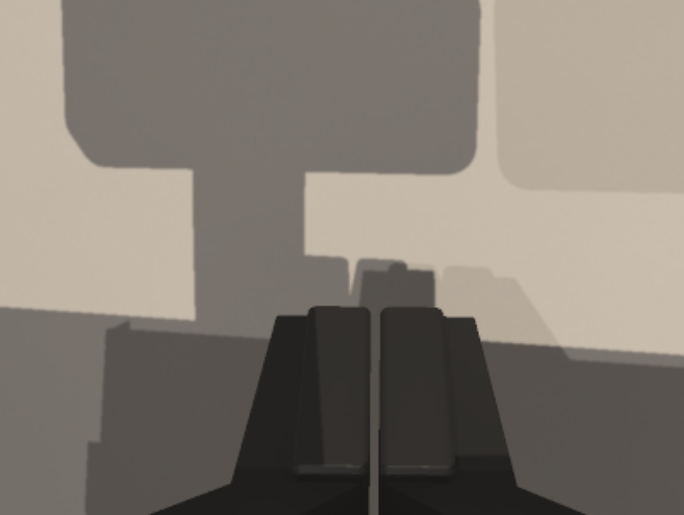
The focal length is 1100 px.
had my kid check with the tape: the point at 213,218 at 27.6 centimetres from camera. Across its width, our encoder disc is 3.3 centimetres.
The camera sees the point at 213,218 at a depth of 27.6 centimetres.
